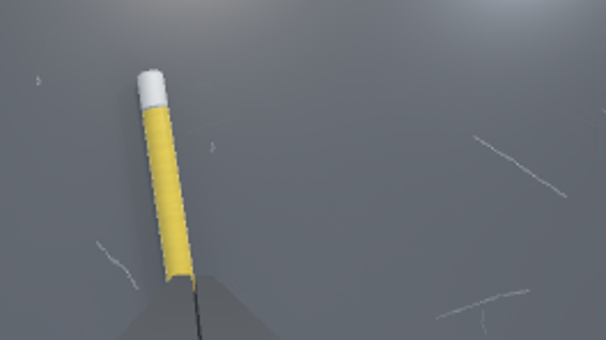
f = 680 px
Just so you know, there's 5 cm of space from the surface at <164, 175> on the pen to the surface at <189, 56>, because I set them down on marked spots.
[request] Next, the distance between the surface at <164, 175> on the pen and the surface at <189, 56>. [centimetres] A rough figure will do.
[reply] 5
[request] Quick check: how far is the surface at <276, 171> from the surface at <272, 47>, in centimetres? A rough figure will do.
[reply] 5
